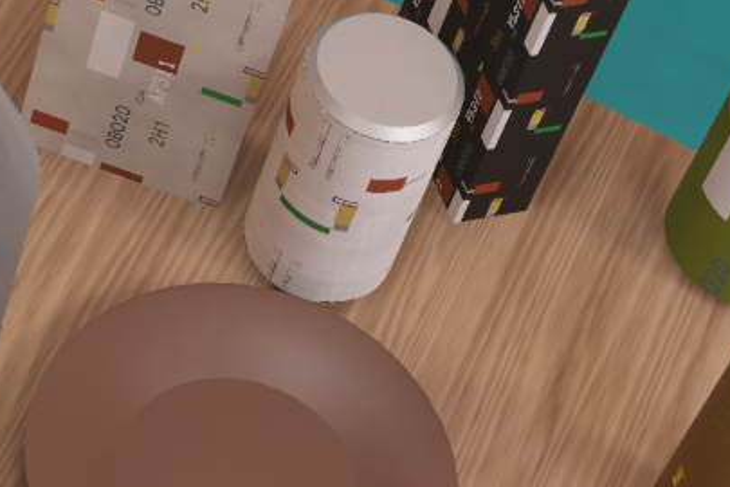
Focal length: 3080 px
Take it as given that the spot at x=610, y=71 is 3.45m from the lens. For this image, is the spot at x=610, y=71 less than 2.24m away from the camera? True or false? false
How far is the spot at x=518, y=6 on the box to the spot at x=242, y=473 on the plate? 0.3m
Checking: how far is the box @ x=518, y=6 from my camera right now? 1.73m
